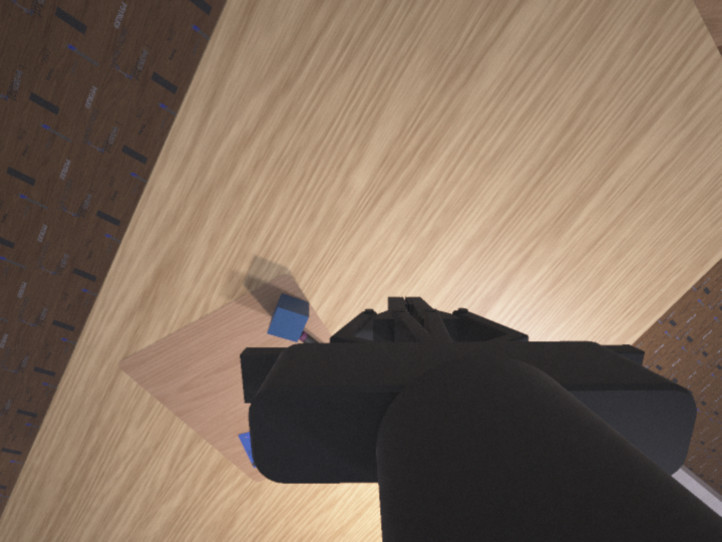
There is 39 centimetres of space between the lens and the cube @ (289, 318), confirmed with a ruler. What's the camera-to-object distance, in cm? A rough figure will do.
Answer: 39 centimetres.
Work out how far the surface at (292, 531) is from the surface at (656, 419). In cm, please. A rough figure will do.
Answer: Roughly 86 centimetres.
